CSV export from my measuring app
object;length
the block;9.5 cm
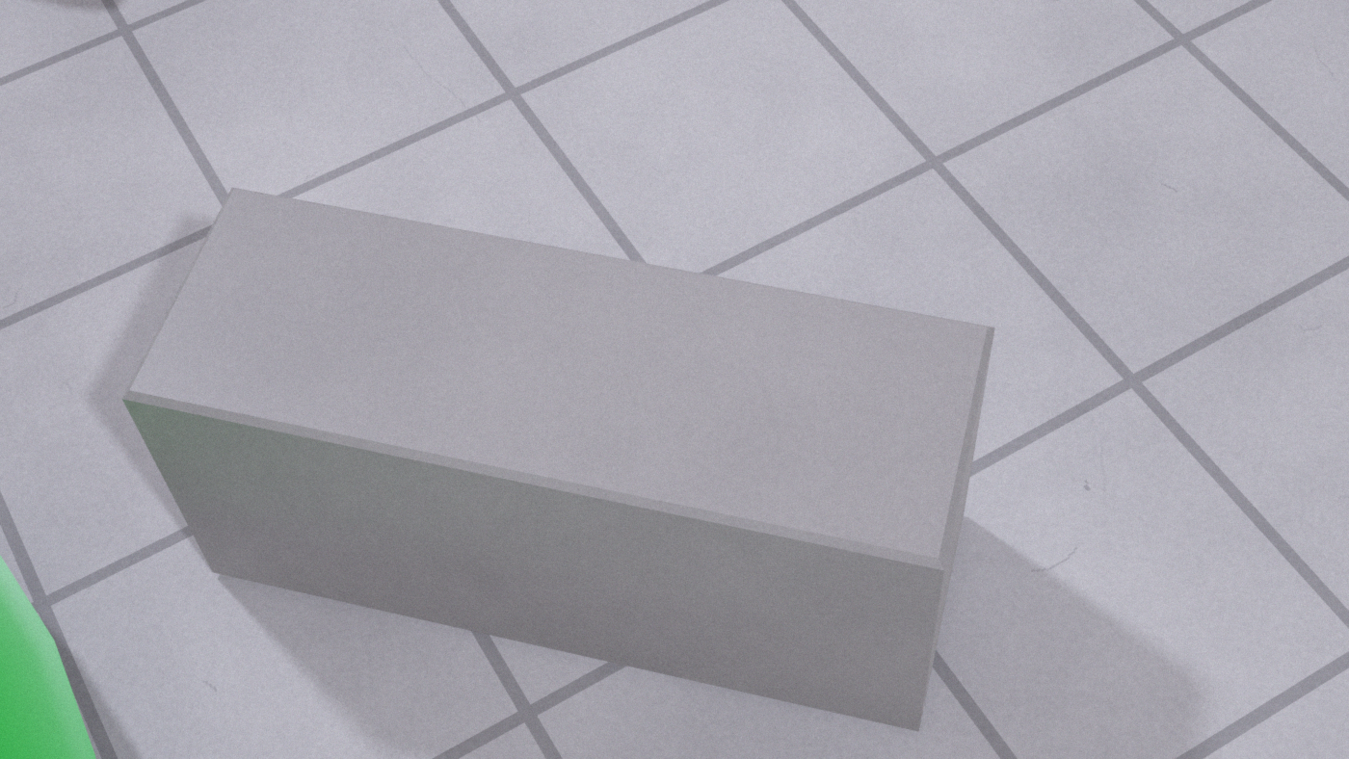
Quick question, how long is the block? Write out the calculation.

Real size ≈ 9.5 cm (as stated)
There's nothing to calculate: the length is 9.5 cm.
